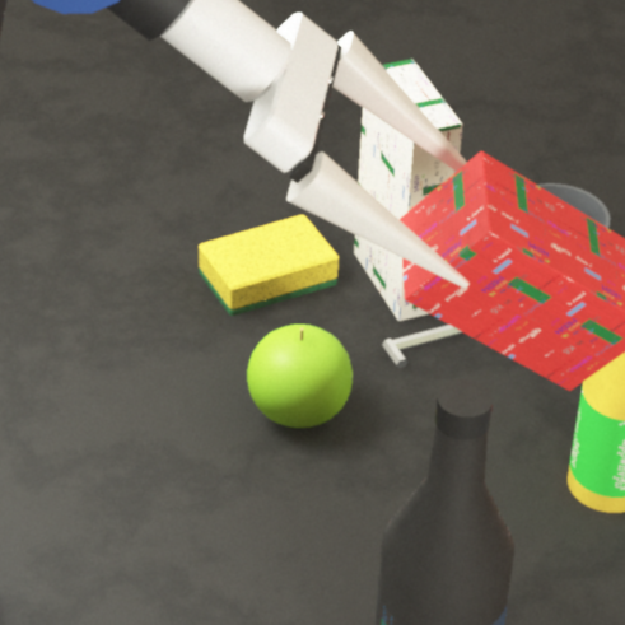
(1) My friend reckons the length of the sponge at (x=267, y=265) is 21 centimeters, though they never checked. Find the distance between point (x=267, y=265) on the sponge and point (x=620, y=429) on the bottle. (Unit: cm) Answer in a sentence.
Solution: In the real scene, point (x=267, y=265) on the sponge and point (x=620, y=429) on the bottle are separated by 34 centimeters, point to point.
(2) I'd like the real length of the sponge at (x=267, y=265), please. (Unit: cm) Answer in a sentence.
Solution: The longest visible dimension of the sponge at (x=267, y=265) is 10 centimeters.
